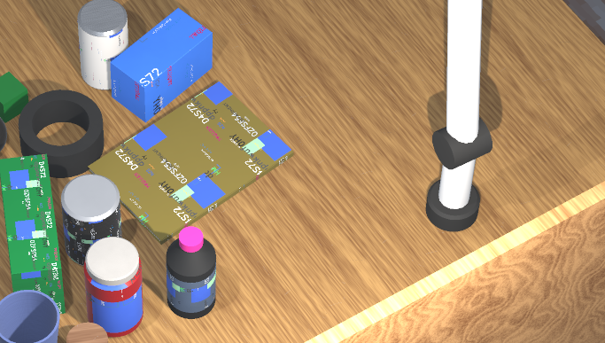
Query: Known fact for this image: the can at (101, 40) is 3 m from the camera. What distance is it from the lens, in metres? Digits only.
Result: 3
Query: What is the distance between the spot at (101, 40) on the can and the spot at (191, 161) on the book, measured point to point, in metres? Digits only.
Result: 0.2
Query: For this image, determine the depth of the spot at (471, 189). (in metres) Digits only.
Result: 2.97
